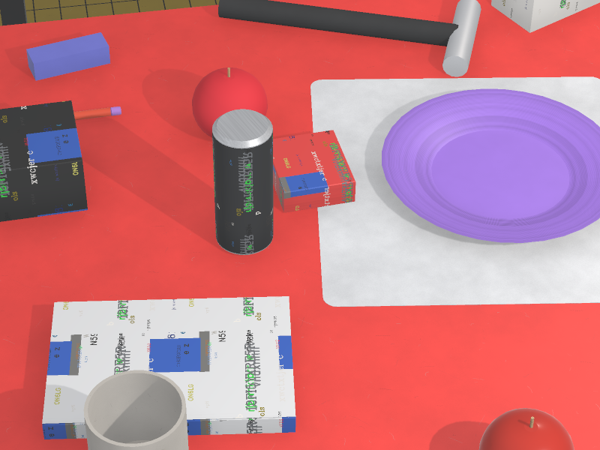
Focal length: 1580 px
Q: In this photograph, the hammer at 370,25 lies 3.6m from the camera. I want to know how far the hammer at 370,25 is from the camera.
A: 3.6m
